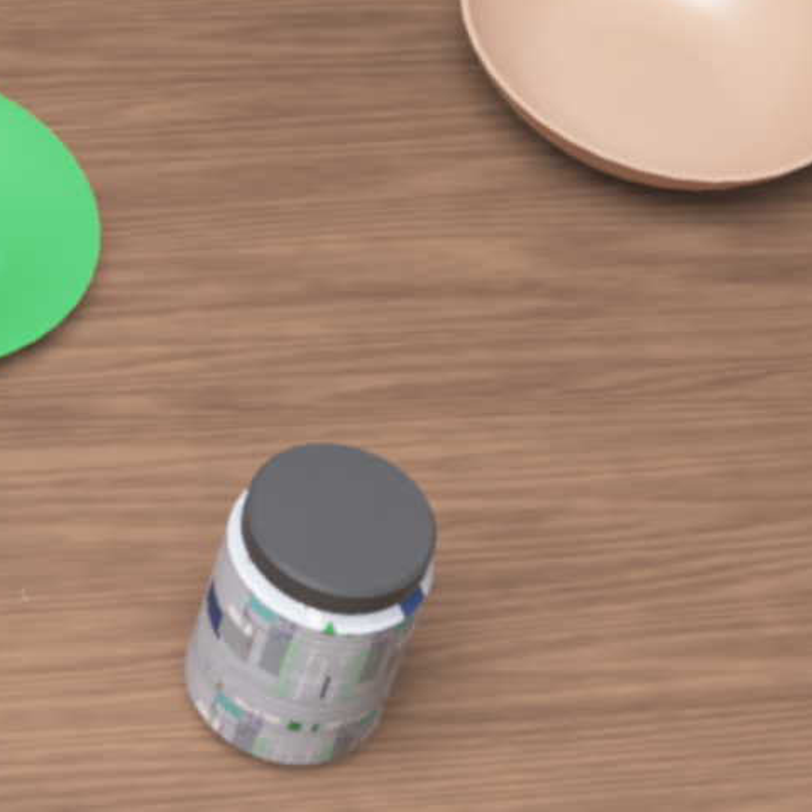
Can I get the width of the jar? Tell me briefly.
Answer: Width-wise, the jar comes in at 0.08 metres.
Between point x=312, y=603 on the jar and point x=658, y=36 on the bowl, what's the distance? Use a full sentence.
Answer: A string stretched from point x=312, y=603 on the jar to point x=658, y=36 on the bowl would measure 0.48 metres.
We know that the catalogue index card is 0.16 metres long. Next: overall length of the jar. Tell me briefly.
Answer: The longest visible dimension of the jar is 0.13 metres.
